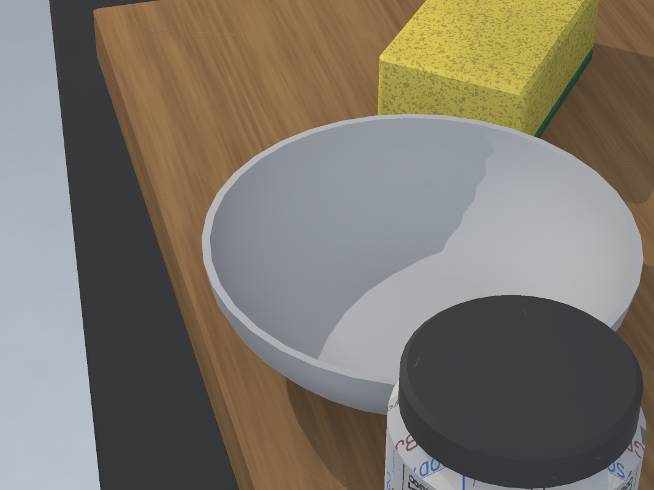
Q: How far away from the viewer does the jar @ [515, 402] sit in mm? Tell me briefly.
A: Depth: 490 mm.
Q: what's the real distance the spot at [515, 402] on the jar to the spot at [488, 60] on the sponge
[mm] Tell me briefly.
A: Around 274 mm.
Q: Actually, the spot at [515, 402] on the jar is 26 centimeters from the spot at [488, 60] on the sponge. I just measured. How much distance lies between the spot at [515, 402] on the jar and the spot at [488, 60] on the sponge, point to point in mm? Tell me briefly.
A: According to the information above, 260 mm.
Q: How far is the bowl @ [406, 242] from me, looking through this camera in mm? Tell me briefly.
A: That's 658 mm.
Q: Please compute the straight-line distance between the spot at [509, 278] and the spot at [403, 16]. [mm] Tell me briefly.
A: I get 197 mm.
